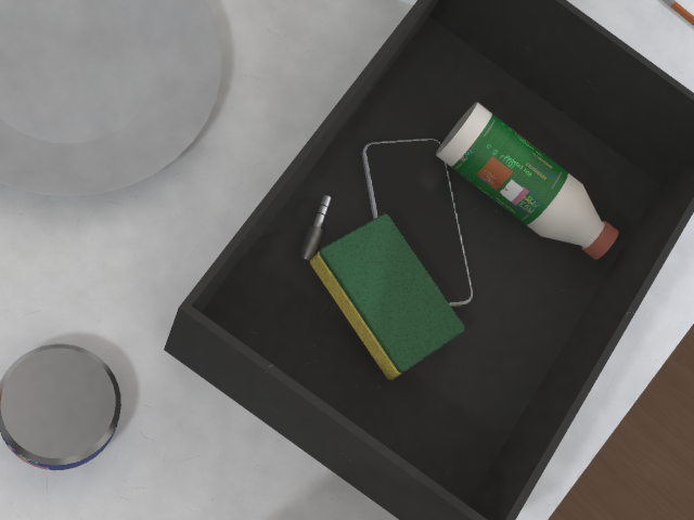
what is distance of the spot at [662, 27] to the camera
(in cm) 105.1 centimeters
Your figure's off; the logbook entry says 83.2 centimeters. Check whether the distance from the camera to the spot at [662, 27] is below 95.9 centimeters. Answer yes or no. yes
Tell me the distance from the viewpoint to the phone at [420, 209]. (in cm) 73.3 centimeters
